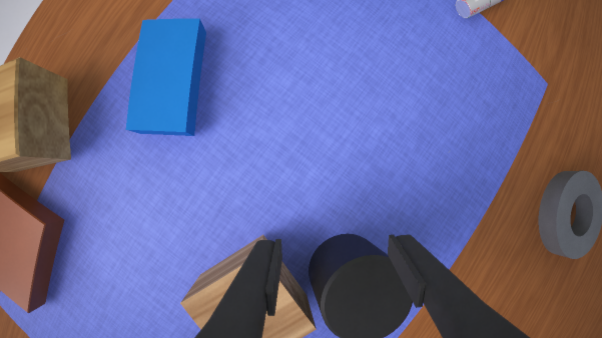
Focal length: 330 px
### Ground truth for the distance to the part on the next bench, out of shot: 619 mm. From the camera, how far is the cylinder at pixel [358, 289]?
131 mm.

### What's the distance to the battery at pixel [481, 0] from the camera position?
178 mm.

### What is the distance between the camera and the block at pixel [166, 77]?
156 mm.

